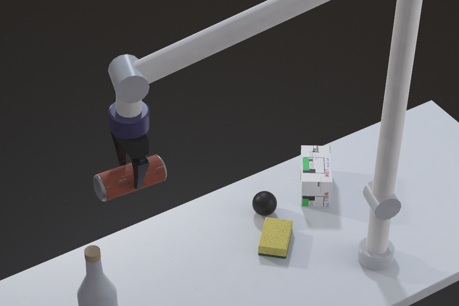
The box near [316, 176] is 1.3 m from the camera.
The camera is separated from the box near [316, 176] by 1.3 m.
